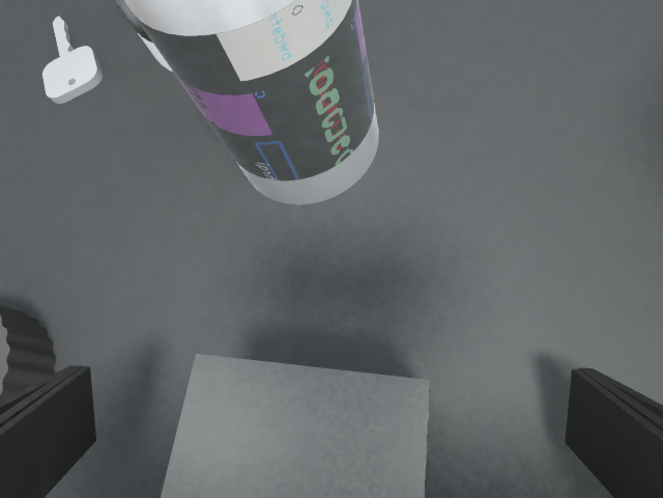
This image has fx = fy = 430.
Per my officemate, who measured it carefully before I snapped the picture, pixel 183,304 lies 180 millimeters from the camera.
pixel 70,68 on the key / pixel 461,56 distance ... 217 millimeters
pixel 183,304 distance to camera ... 180 millimeters
